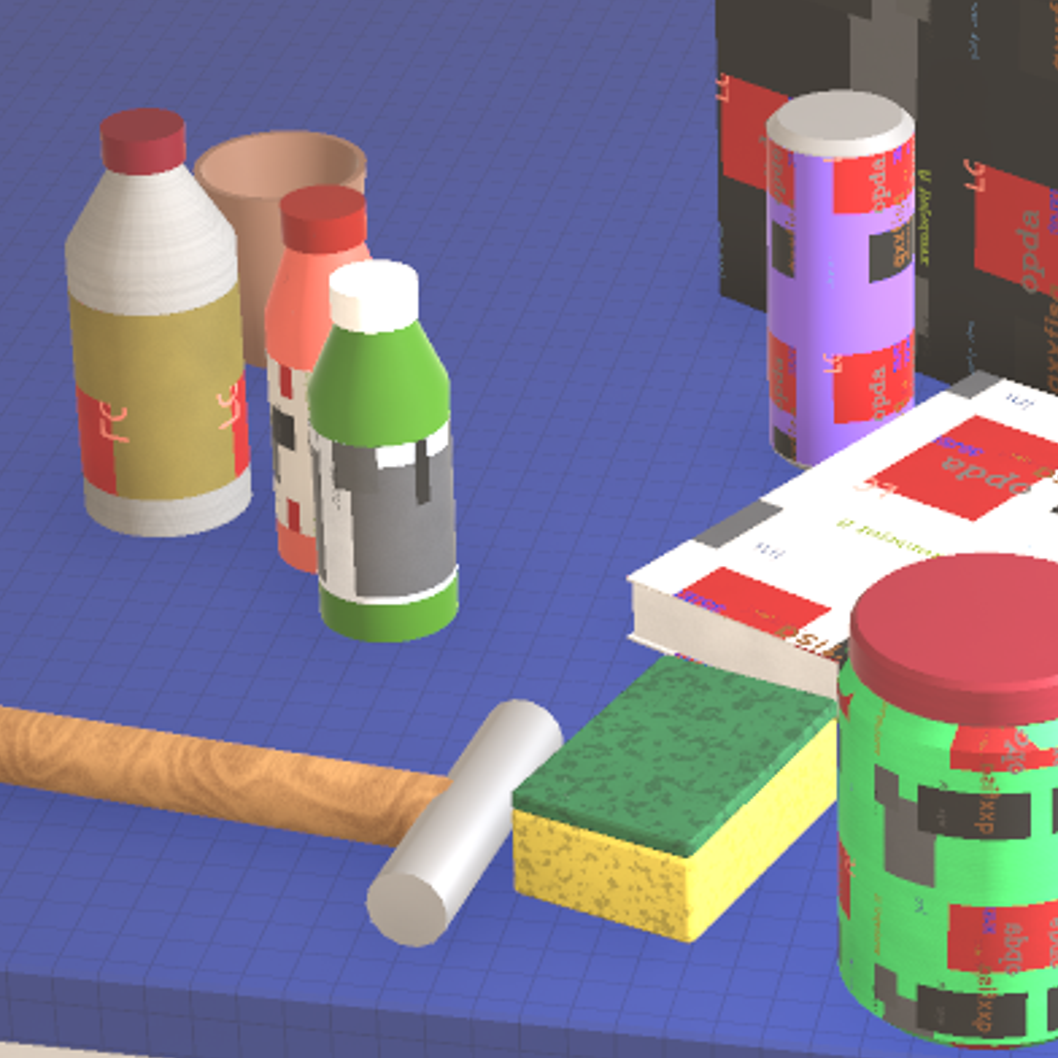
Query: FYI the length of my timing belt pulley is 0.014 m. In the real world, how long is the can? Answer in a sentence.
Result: The longest visible dimension of the can is 0.13 m.
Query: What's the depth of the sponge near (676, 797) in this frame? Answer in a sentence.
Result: The camera is separated from the sponge near (676, 797) by 1.51 m.
